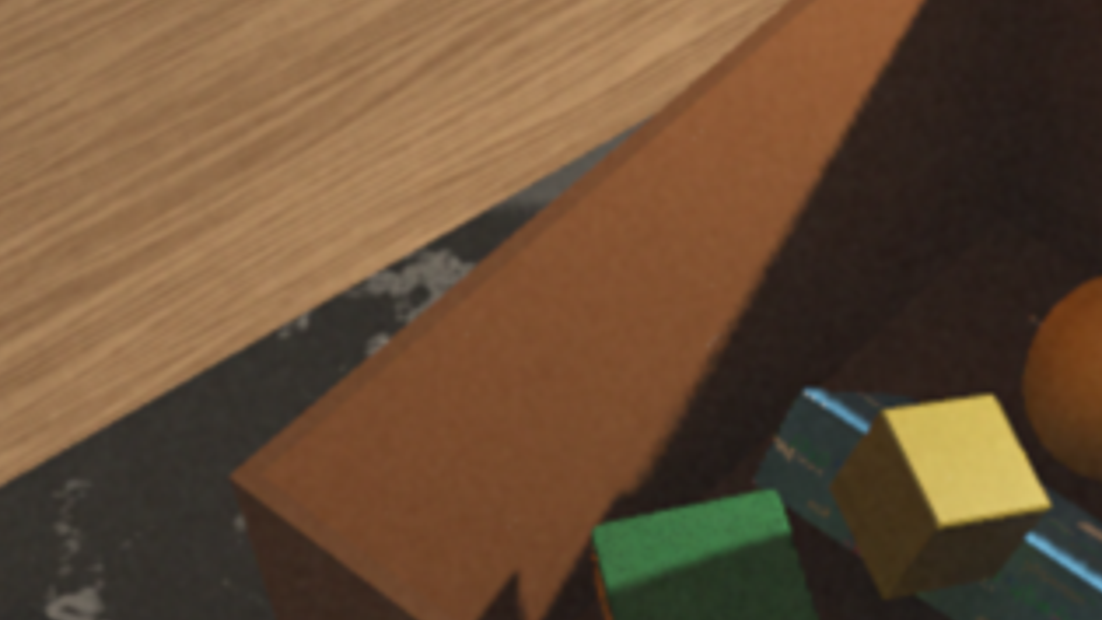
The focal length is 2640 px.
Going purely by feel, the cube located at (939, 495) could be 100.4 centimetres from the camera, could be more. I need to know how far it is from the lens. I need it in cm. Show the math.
Actual size ≈ 6.3 cm
Edges: (856, 534), (1018, 453)
Apparent size = √((1018 − 856)² + (534 − 453)²) = 181 px
Depth = focal length × actual size ÷ apparent size = 2640 × 6.3 ÷ 181 = 91.9 cm
